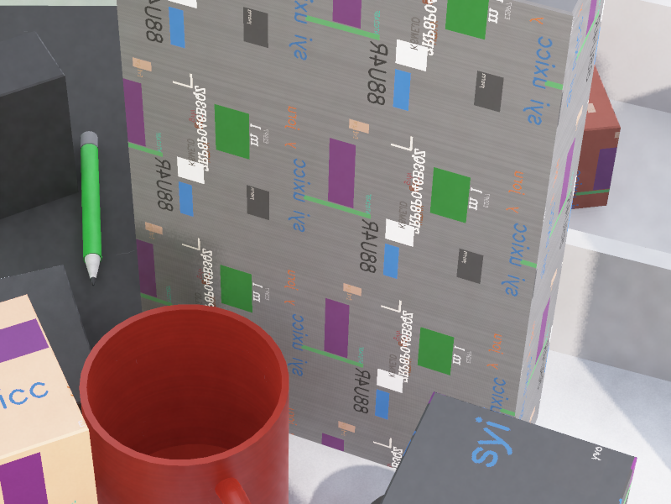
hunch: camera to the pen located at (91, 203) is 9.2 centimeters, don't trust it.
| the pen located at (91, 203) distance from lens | 95.1 centimeters |
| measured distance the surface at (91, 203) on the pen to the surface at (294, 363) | 18.6 centimeters |
